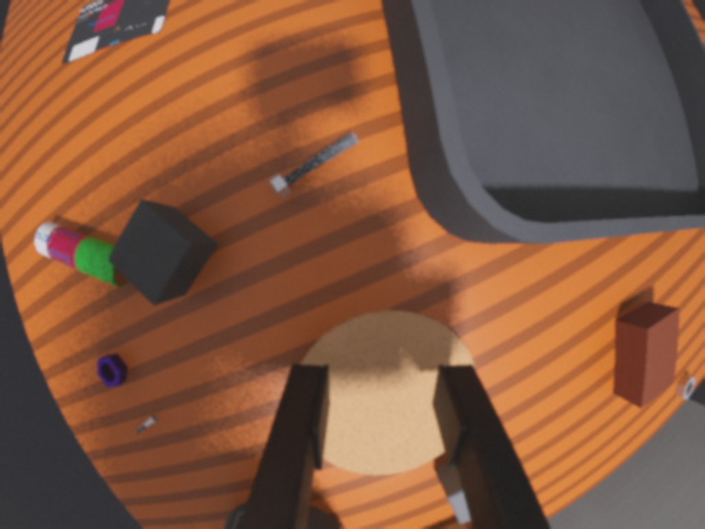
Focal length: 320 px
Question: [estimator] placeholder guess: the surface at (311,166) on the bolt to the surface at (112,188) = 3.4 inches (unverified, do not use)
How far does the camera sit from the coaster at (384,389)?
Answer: 5.6 inches or so.

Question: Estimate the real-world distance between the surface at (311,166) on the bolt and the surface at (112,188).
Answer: Just about 4.2 inches.

